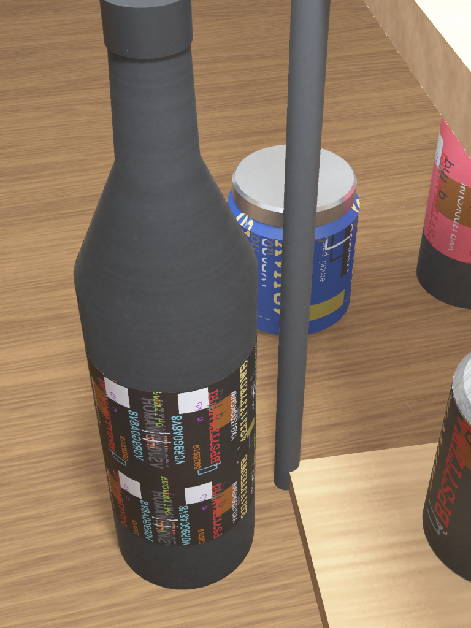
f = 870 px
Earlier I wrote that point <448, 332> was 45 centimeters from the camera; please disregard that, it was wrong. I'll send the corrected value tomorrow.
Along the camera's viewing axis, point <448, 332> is 60 centimeters out.
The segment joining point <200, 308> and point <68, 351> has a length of 28 centimeters.
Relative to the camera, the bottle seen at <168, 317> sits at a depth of 33 centimeters.
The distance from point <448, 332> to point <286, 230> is 26 centimeters.
